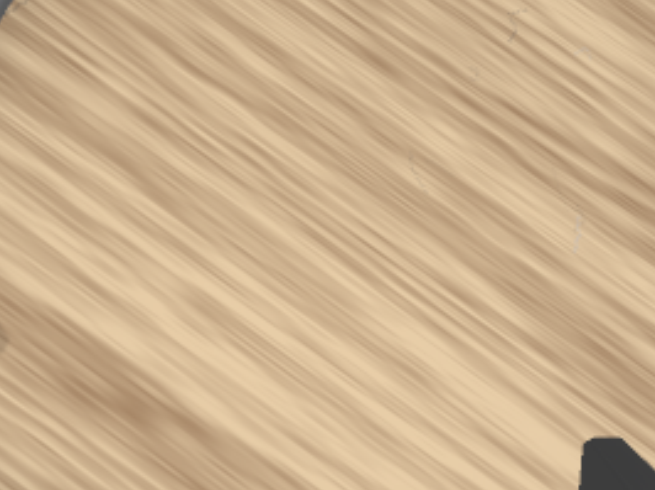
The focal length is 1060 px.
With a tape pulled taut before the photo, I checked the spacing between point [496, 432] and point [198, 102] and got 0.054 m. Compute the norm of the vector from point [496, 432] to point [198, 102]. 0.054 m.
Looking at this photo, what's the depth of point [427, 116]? 0.139 m.
